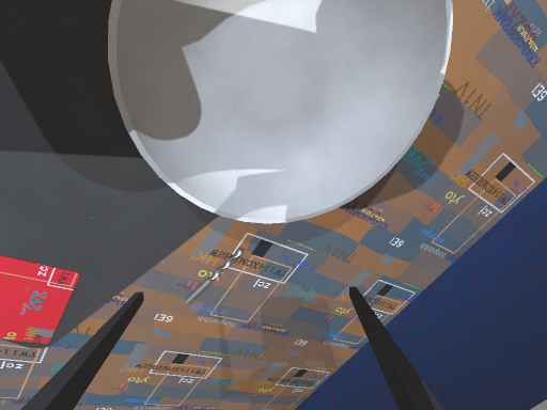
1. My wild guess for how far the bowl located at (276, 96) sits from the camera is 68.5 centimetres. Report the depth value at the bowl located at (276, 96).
18.5 centimetres
